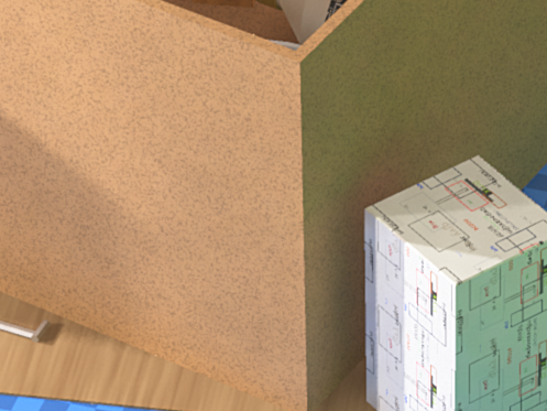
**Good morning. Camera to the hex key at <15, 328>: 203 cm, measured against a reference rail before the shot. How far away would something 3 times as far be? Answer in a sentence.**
Going by the figure you gave, it's 609 cm.

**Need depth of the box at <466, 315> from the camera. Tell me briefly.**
190 cm from the camera.

